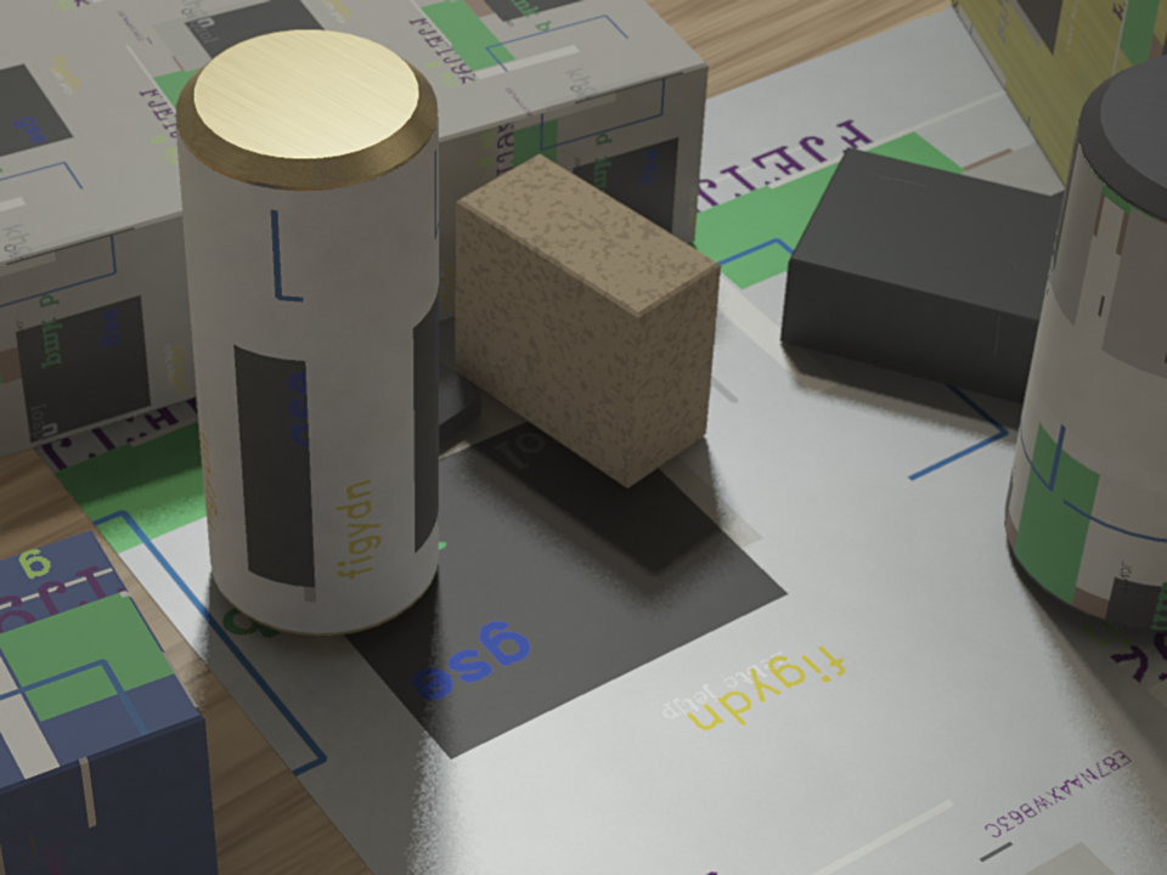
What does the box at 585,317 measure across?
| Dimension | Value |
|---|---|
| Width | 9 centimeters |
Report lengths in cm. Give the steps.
True size = 9.0 cm, as given
Answer: 9.0 cm
